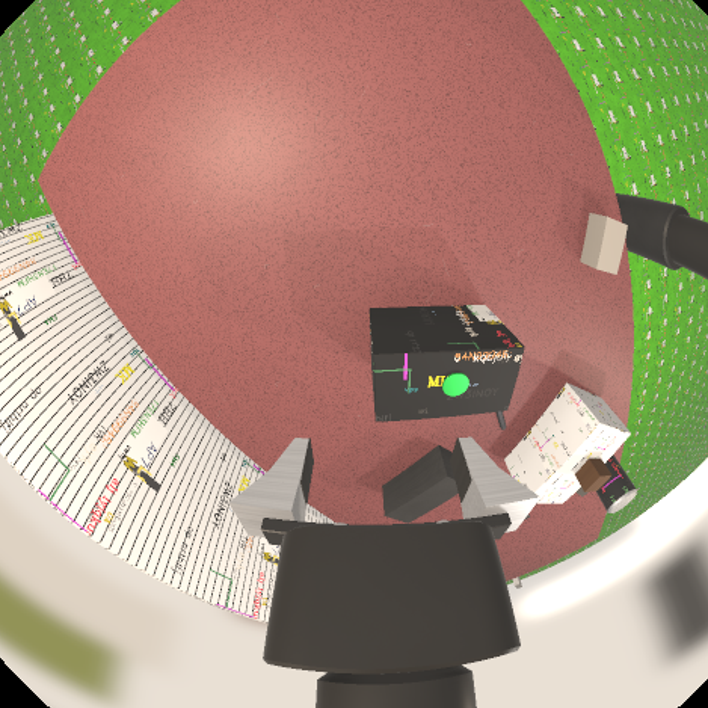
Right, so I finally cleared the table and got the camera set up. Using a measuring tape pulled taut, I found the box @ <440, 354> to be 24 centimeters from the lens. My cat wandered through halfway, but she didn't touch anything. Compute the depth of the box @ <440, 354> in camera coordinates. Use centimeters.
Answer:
24 centimeters.
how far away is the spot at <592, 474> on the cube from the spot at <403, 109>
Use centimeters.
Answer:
53.5 centimeters.
